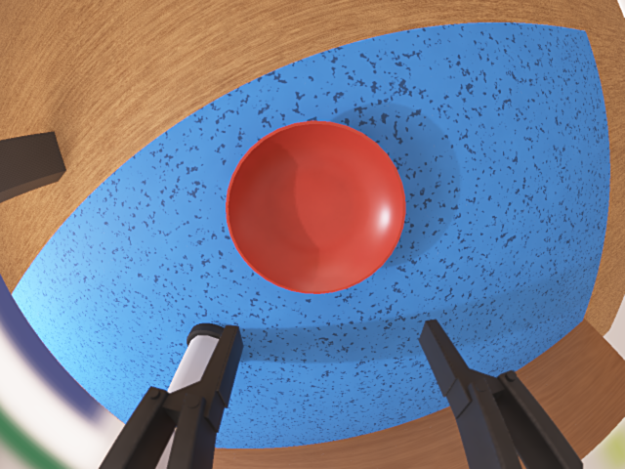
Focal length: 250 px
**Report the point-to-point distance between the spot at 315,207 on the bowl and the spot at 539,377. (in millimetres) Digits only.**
729

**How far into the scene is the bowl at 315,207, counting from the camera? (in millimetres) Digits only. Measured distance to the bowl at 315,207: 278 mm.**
278

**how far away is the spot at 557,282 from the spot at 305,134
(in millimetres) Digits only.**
571

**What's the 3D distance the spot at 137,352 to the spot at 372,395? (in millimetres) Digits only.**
495

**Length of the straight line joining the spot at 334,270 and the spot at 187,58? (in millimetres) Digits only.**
1273

